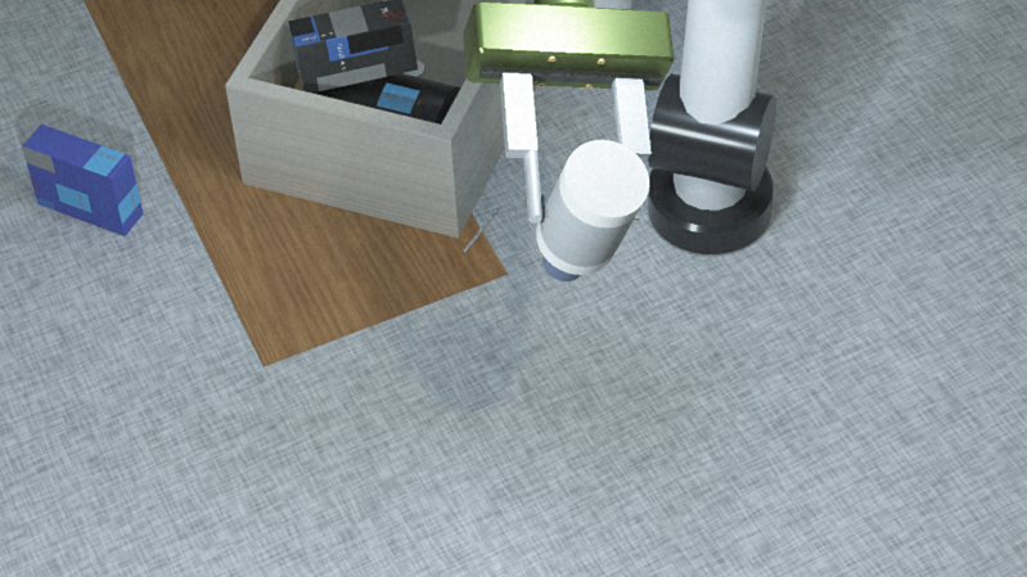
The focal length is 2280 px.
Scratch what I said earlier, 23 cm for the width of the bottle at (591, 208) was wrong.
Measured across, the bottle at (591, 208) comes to 5 cm.
